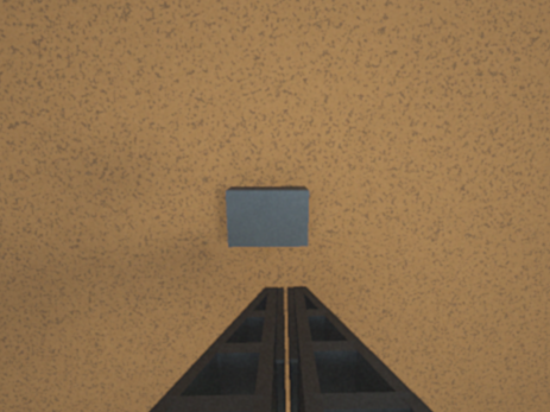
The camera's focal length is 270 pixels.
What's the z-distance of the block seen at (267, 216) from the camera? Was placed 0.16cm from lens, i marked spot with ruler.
I think there's been a mix-up: it looks like 19cm, not 0.16cm.

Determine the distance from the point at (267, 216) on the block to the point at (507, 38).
About 21cm, straight-line.

